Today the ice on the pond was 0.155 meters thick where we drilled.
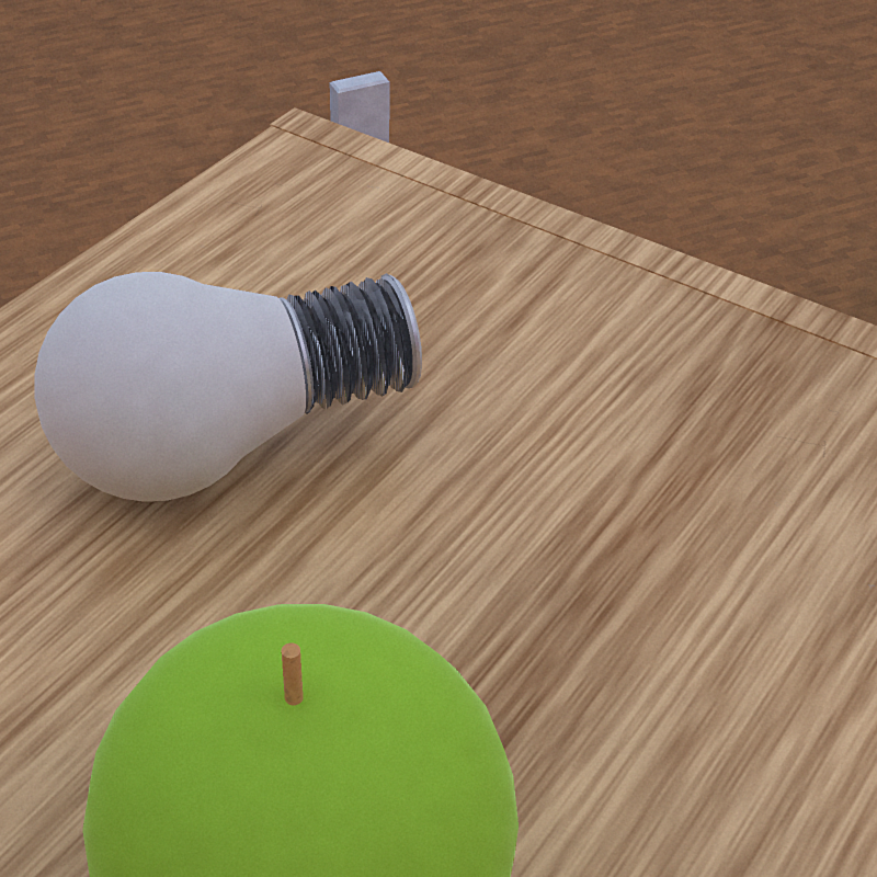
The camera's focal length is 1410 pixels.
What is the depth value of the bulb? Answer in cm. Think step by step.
Physical span ≈ 3.7 cm
Opposite edges: (228, 288), (228, 471)
Apparent span = 471 - 288 = 183 px
Distance = focal length × physical span / apparent span = 1410 × 3.7 / 183 = 28.5 cm
